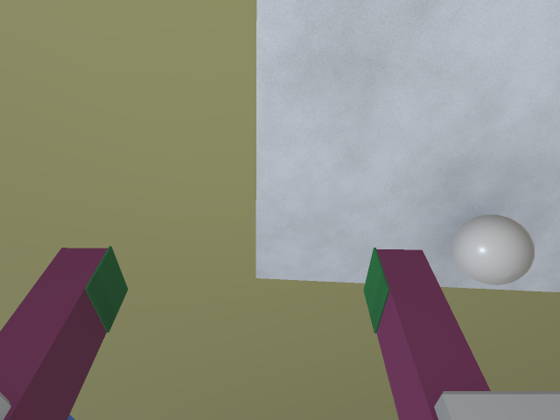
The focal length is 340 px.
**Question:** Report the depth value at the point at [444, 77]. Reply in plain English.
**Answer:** The range from the camera to the point at [444, 77] is 15.8cm.

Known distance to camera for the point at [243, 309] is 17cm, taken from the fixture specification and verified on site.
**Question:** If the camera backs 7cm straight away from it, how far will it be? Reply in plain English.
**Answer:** That comes to 24cm.

